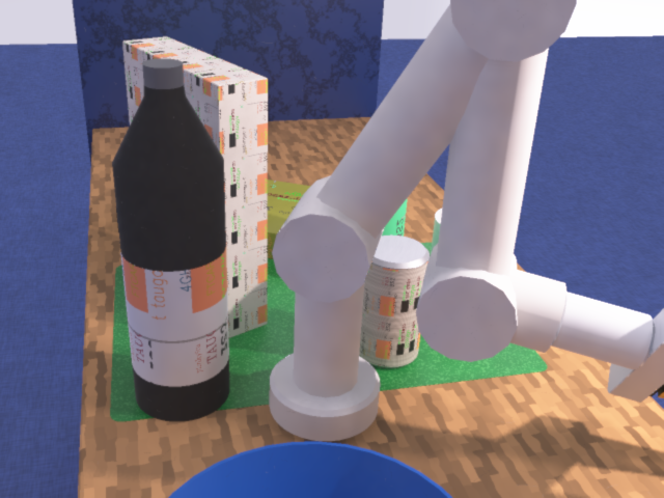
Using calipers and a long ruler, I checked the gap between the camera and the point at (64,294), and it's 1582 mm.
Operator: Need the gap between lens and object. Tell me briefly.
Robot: It's 1582 mm away.
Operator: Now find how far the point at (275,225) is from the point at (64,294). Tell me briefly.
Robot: I get 1014 mm.
